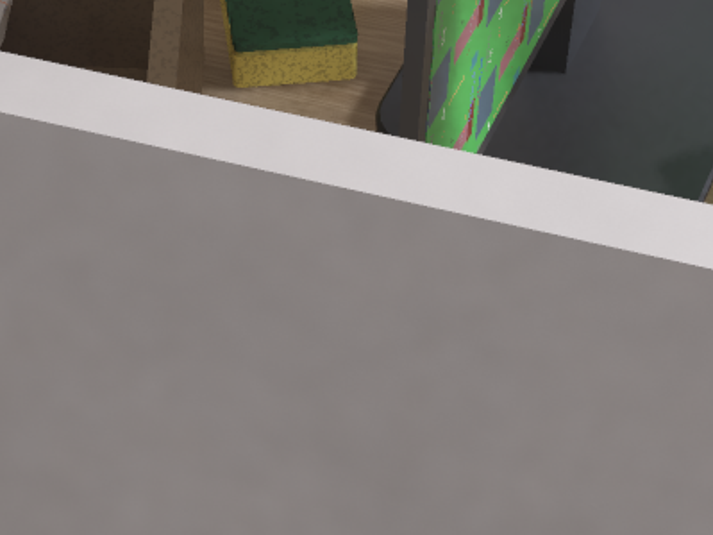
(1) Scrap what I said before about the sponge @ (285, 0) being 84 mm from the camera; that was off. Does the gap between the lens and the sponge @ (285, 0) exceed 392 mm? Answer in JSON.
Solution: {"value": true}
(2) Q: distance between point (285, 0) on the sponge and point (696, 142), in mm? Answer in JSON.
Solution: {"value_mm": 221}
